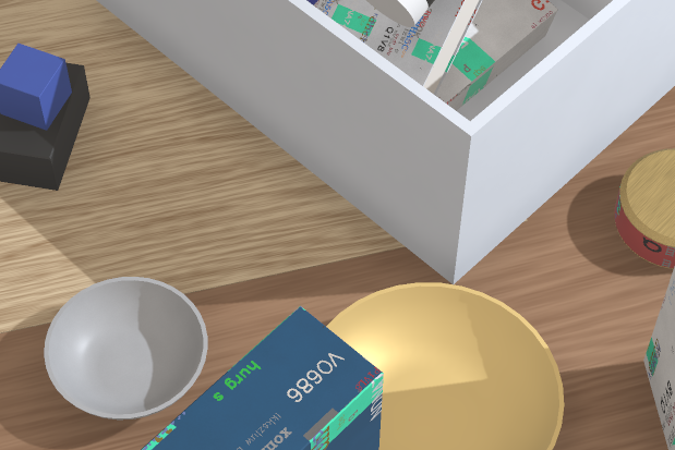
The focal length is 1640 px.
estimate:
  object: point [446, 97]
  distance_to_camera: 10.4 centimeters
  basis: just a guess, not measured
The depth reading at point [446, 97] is 118.3 centimeters.
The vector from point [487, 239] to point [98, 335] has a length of 27.6 centimeters.
